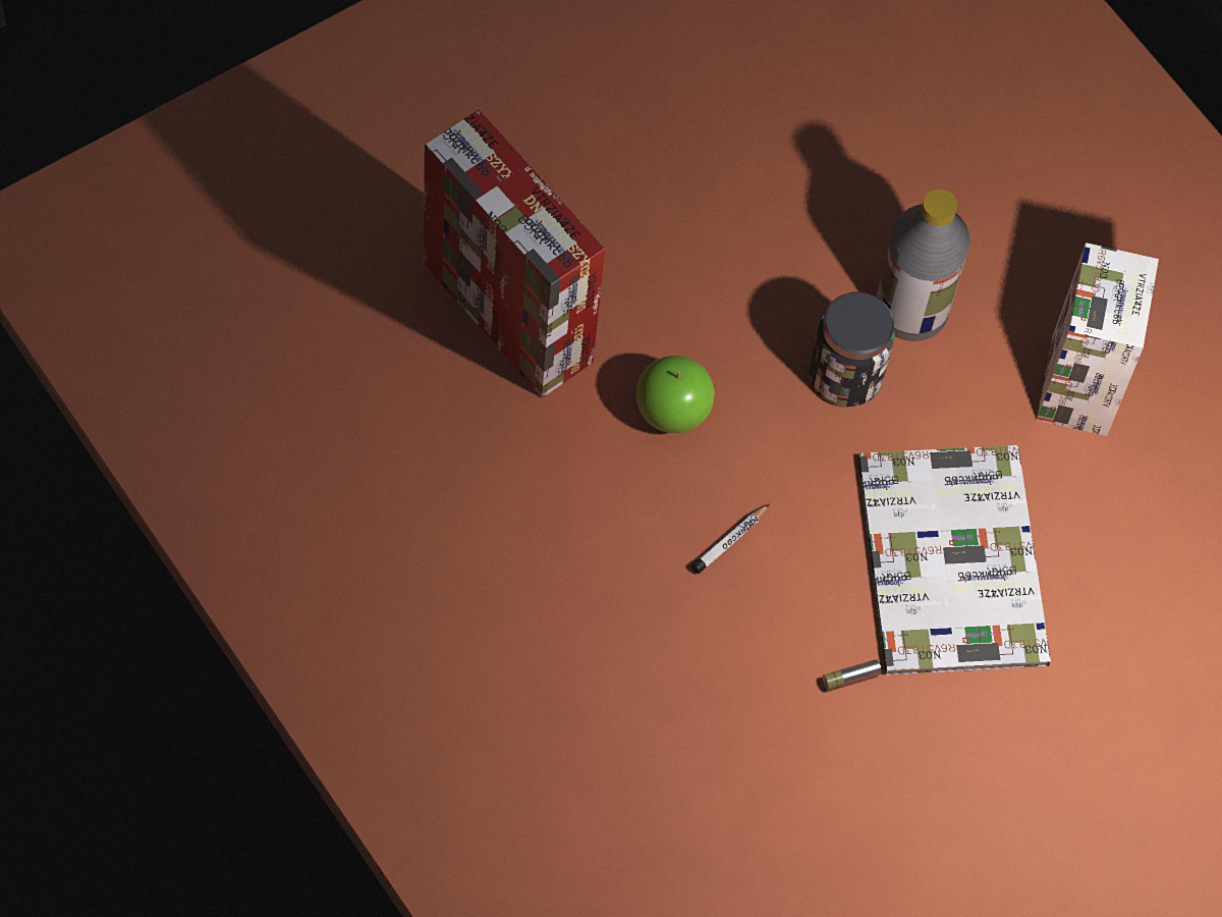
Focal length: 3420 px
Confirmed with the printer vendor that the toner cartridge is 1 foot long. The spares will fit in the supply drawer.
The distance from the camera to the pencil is 10 feet.
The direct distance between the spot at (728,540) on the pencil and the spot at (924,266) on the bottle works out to 1 foot.
